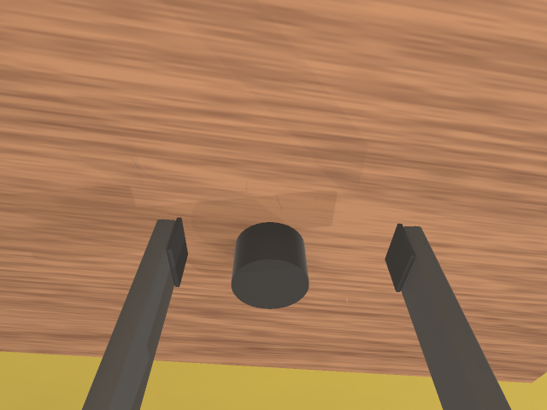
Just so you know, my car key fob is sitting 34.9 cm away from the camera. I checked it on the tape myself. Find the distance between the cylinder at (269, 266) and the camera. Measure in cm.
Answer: 15.2 cm.
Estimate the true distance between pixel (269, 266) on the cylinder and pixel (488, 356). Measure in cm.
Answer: 21.2 cm.
